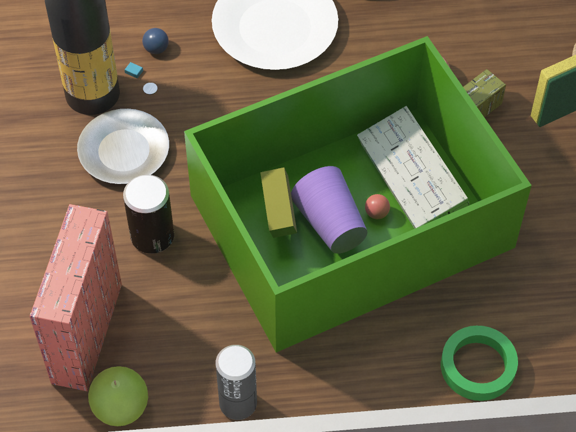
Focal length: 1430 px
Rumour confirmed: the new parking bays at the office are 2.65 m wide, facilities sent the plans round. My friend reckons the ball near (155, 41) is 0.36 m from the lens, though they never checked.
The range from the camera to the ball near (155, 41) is 2.31 m.
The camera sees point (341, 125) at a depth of 2.22 m.
